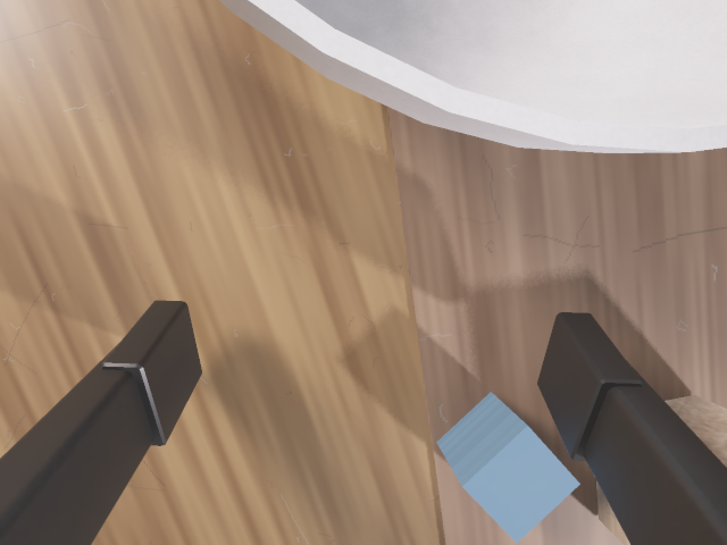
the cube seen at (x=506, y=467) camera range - 113 mm
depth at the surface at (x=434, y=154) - 125 mm
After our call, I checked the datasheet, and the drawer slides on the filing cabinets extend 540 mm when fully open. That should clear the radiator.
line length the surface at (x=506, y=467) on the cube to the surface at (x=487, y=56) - 106 mm
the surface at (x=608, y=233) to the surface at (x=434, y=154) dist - 60 mm
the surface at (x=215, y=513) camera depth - 130 mm
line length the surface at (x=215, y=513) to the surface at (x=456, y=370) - 85 mm
